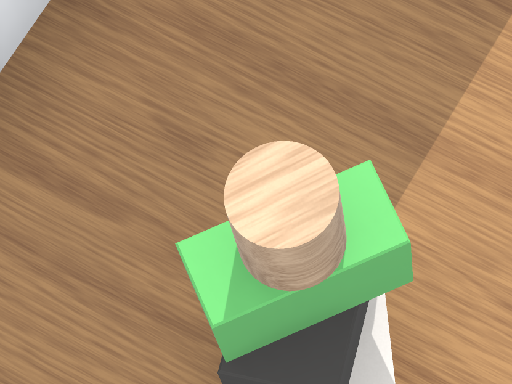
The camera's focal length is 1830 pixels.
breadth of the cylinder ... 3 centimeters
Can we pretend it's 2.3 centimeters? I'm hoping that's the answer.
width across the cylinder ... 3 centimeters
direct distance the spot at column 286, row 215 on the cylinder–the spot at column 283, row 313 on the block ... 5 centimeters
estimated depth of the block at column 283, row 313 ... 53 centimeters
